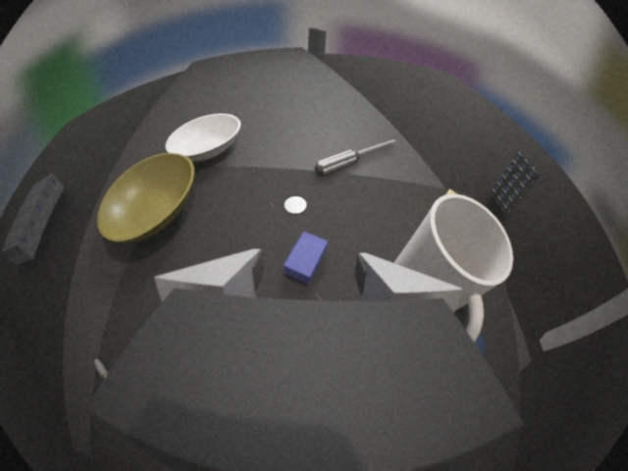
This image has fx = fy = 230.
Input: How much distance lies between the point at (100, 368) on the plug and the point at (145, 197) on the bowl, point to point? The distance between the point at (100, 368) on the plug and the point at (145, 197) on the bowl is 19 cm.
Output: 19 cm
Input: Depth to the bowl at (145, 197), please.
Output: 21.4 cm
